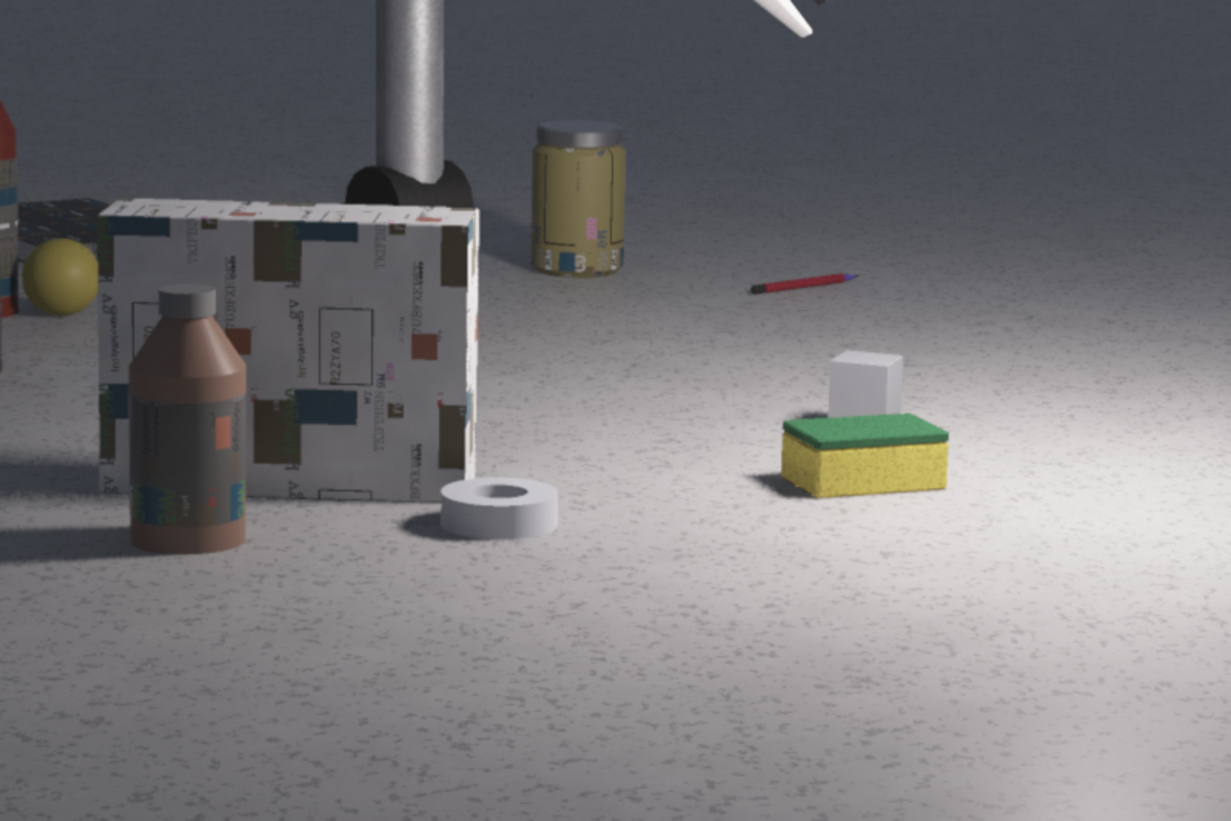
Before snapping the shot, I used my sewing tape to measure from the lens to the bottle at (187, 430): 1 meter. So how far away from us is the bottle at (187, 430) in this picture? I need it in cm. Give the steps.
Distance from the camera: about 100.0 cm (from the question)
No estimate is needed, so the answer is 100.0 cm.
